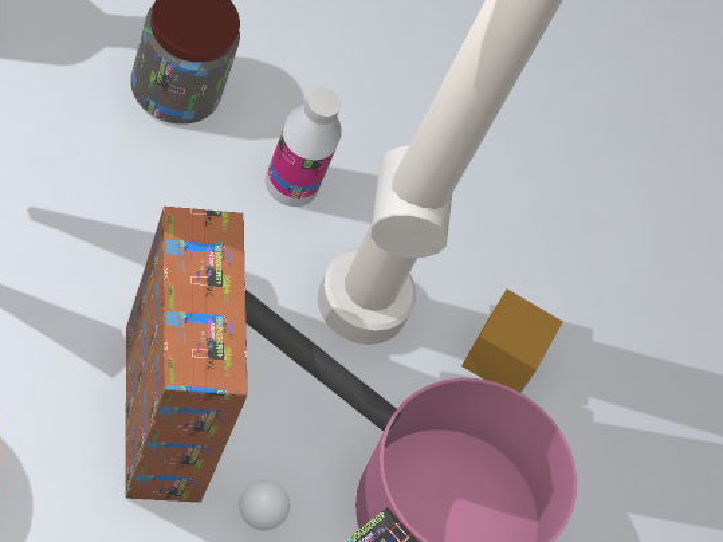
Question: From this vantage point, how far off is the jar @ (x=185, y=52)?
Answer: around 1.94 meters

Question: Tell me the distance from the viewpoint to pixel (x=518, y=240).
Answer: around 2.06 meters

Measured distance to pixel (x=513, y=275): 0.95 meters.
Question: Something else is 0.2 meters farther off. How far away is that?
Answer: 1.15 meters

